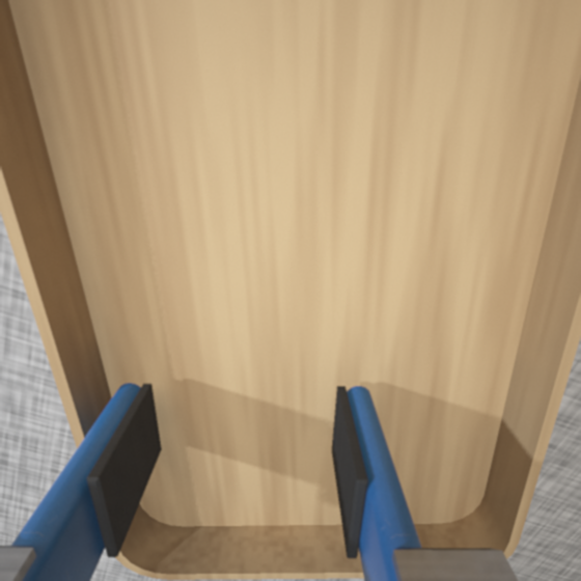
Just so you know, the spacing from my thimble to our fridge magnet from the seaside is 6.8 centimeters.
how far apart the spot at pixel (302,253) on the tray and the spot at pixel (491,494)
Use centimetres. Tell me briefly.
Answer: About 9.7 cm.
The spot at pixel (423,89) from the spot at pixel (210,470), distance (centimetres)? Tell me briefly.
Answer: roughly 11.8 cm
